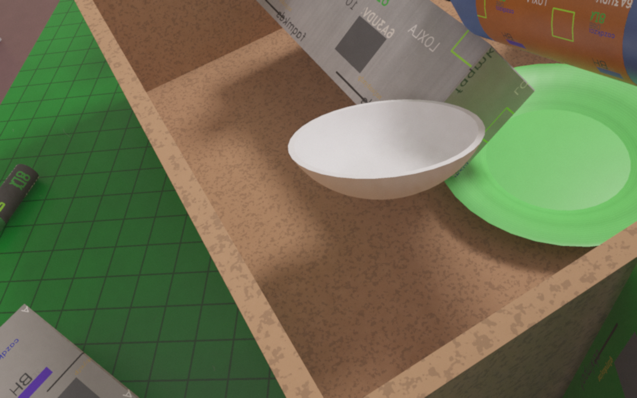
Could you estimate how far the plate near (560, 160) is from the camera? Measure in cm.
About 36.7 centimeters.
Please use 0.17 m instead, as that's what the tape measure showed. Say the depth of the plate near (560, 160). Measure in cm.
17 centimeters.
